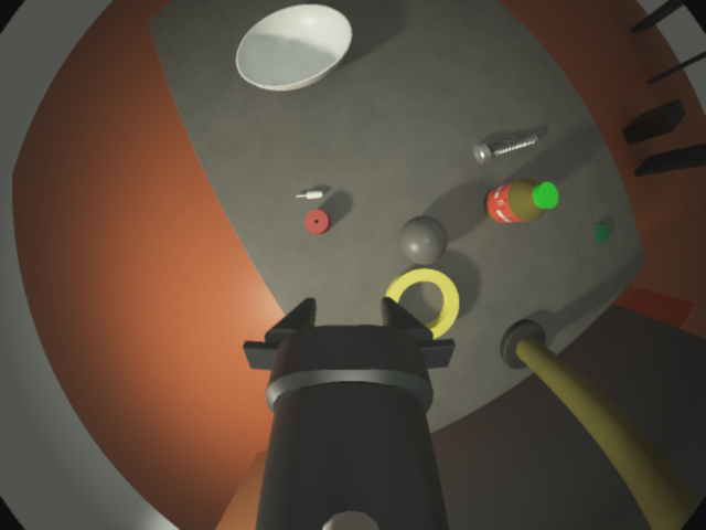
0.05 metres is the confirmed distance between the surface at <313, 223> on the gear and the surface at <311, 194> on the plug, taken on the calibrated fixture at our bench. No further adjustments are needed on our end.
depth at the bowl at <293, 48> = 0.38 metres
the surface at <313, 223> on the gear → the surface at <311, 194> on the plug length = 0.05 metres
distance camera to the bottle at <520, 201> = 0.29 metres
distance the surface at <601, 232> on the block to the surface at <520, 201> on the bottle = 0.3 metres
